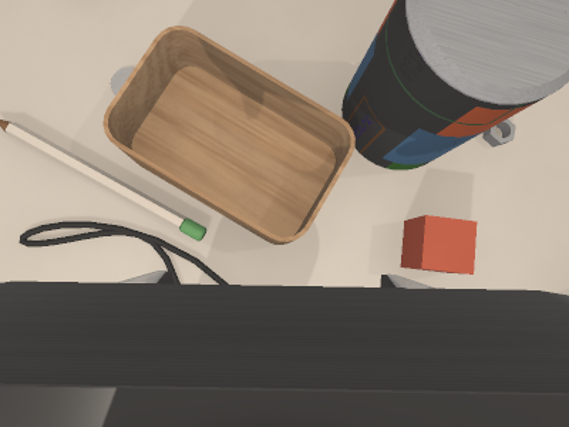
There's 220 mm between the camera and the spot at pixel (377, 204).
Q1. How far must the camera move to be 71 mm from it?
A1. That would be 149 mm.

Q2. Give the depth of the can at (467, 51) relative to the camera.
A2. 125 mm.

